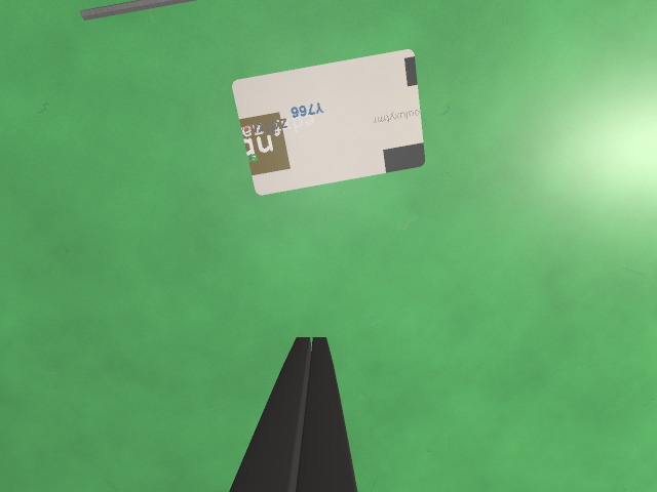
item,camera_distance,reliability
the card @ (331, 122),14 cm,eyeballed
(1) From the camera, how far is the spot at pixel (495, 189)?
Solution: 18.5 cm.
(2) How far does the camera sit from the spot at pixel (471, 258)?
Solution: It's 19.4 cm away.
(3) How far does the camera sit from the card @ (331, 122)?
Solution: 17.3 cm or so.
